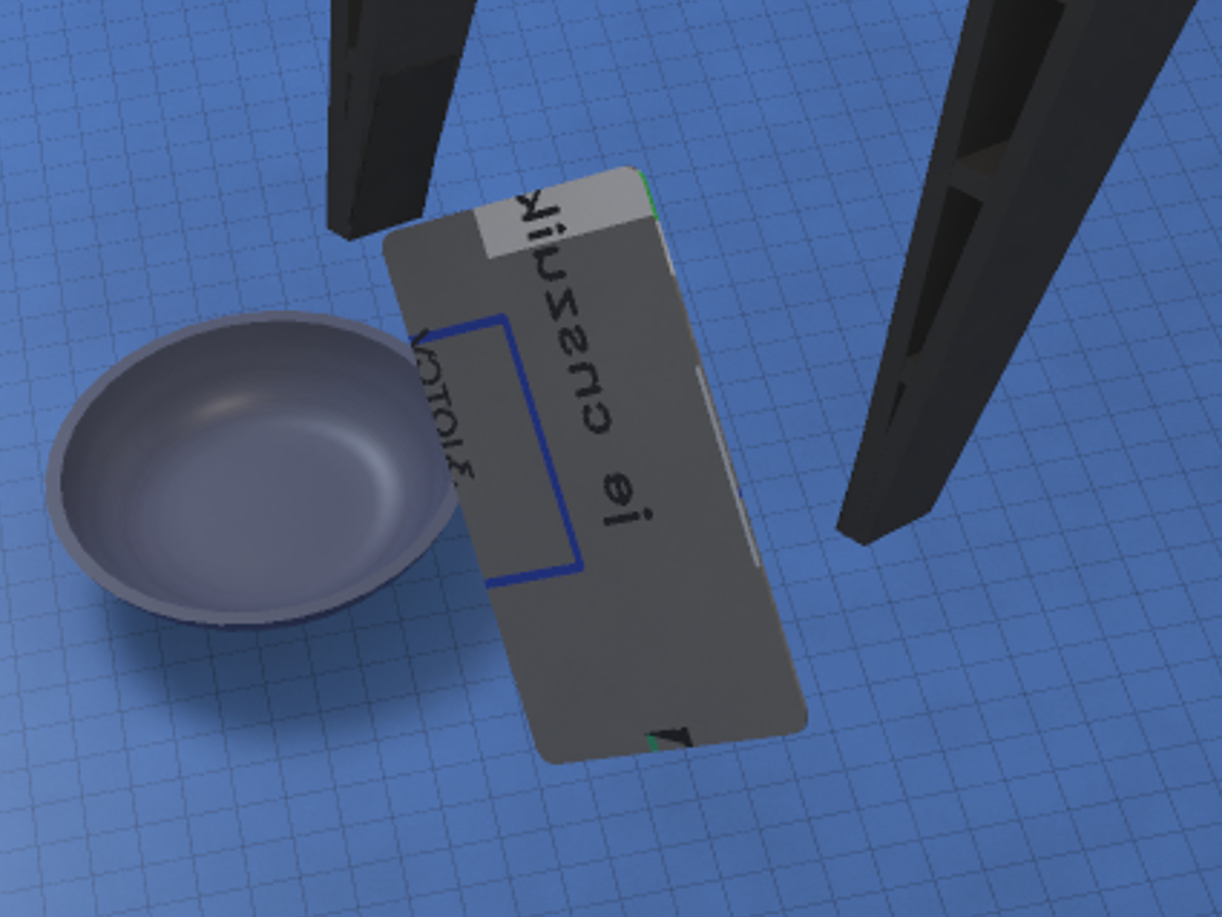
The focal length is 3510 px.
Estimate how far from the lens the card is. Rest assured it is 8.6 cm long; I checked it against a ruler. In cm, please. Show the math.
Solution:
True size: about 8.6 cm (your figure)
Edge pixels: (509, 198), (676, 748)
Apparent size = sqrt((676 - 509)^2 + (748 - 198)^2) = 575 px
Distance from the camera = focal length * true size / apparent size = 3510 * 8.6 / 575 = 52.5 cm
